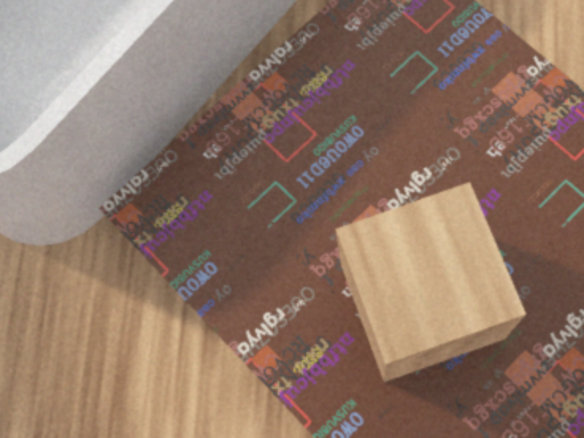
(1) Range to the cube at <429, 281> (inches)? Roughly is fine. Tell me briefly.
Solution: The camera is separated from the cube at <429, 281> by 8in.
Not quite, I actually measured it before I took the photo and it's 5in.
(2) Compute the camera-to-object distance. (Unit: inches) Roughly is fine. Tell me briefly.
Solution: The camera is separated from the cube at <429, 281> by 5in.
